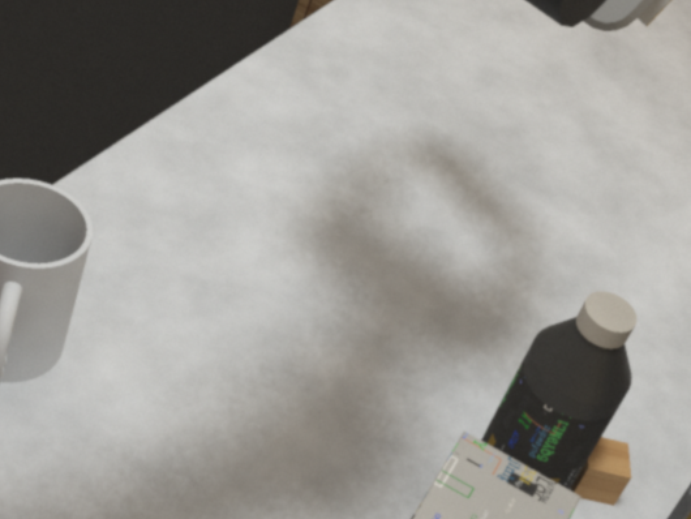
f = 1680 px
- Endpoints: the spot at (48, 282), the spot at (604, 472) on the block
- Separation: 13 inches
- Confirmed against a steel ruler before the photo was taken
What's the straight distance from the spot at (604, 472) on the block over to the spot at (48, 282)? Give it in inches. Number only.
13
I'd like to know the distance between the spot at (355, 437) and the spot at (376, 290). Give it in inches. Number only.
4.9
